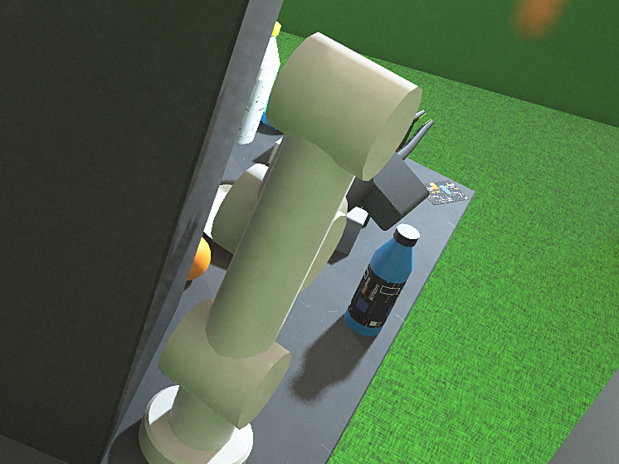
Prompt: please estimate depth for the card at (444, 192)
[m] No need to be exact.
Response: Around 1.7 metres

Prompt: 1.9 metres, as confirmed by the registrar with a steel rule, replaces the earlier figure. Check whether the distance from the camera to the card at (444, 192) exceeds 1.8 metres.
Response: Yes

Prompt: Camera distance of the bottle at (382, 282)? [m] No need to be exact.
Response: Around 1.4 metres

